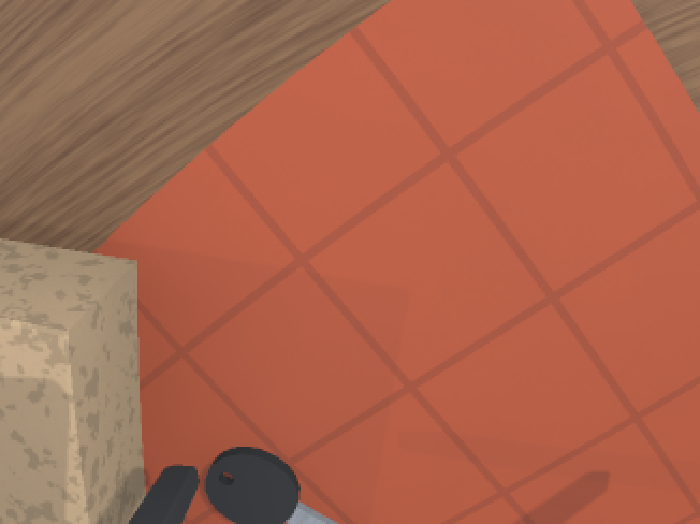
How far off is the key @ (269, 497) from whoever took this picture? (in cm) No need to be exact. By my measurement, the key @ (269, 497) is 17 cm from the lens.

17

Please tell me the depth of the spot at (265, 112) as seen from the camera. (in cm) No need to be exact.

14

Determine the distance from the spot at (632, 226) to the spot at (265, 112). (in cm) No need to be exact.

8

